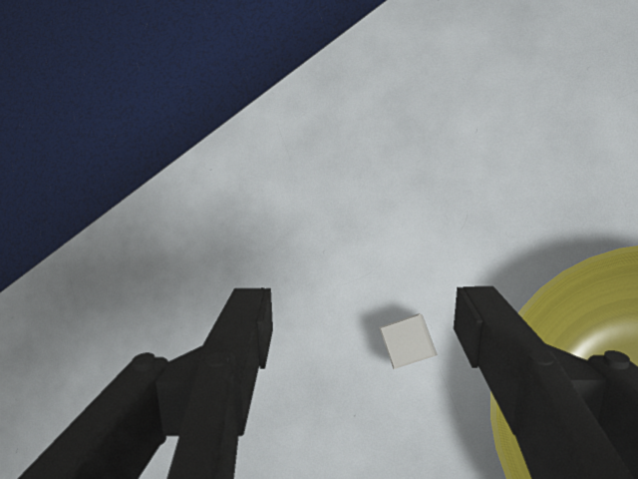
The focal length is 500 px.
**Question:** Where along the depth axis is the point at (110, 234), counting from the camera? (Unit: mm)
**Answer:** 397

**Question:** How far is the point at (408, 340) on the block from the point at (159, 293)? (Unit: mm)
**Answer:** 192

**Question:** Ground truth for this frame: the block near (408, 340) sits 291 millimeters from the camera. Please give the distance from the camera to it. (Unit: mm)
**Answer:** 291

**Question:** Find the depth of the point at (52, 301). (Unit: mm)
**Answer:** 400

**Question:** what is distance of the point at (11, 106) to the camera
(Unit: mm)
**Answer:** 1485

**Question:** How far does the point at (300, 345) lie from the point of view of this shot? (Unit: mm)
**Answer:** 335

